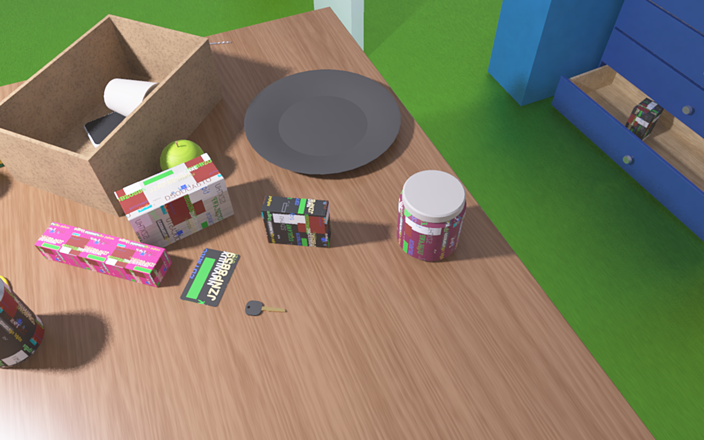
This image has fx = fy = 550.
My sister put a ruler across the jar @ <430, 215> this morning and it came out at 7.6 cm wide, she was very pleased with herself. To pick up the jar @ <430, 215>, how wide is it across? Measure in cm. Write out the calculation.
Physical span ≈ 7.6 cm (given)
There's nothing to calculate: the width is 7.6 cm.
